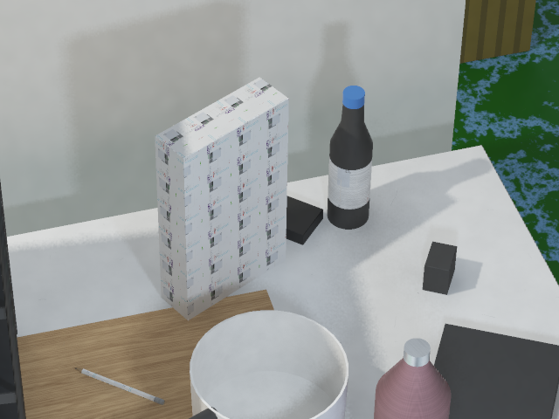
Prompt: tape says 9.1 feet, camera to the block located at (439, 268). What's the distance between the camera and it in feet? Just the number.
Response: 9.1

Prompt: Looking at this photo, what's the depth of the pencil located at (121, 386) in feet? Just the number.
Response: 8.8

